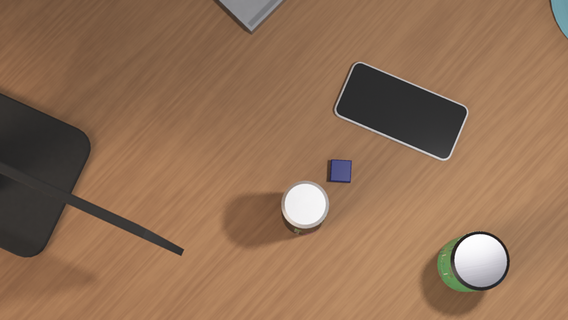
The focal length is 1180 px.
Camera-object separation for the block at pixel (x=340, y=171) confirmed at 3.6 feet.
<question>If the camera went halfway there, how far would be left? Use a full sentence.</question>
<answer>It works out to 1.8 feet.</answer>
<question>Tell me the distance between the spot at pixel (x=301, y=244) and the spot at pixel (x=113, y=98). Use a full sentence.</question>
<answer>The segment joining the spot at pixel (x=301, y=244) and the spot at pixel (x=113, y=98) has a length of 0.7 feet.</answer>
